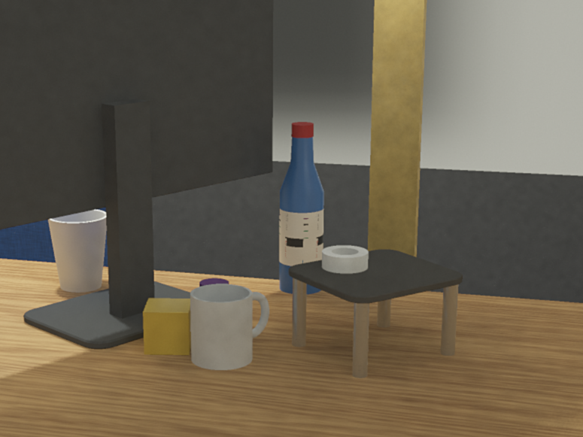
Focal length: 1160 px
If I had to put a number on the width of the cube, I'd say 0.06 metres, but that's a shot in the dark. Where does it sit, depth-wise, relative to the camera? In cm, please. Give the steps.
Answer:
Actual size ≈ 5.5 cm
Opposite edges: (144, 326), (190, 326)
Apparent size = 190 - 144 = 46 px
Depth = focal length · actual size / apparent size = 1160 · 5.5 / 46 = 138.7 cm
